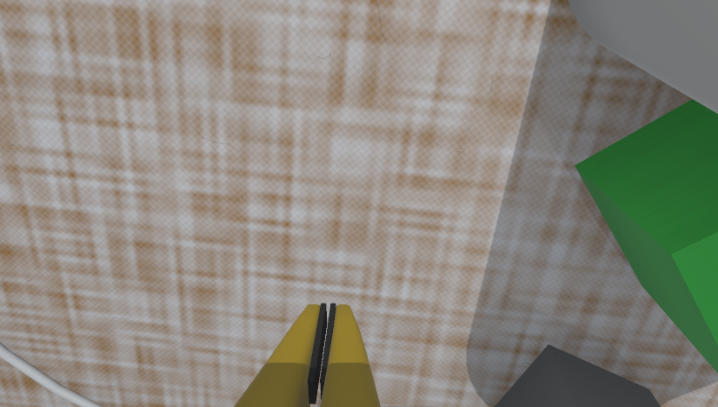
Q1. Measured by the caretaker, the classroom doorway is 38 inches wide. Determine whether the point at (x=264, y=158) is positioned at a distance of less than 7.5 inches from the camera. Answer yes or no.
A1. yes

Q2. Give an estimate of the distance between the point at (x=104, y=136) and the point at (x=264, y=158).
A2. about 2.1 inches

